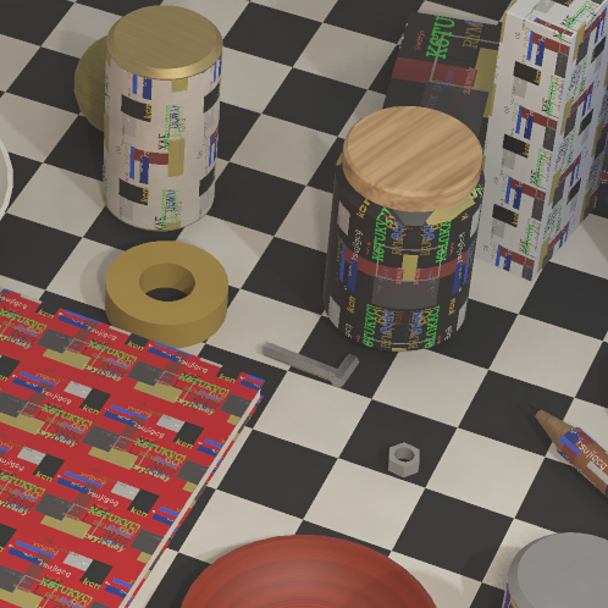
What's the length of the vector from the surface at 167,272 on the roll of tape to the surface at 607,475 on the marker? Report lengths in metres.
Just about 0.28 m.
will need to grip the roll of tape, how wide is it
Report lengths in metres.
Around 0.07 m, I'd say.
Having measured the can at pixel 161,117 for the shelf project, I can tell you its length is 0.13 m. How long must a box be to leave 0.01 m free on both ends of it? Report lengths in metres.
Going by the figure you gave, it's 0.15 m.
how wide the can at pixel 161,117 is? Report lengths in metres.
0.06 m
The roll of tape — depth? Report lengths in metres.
The camera is 1.63 m from the roll of tape.
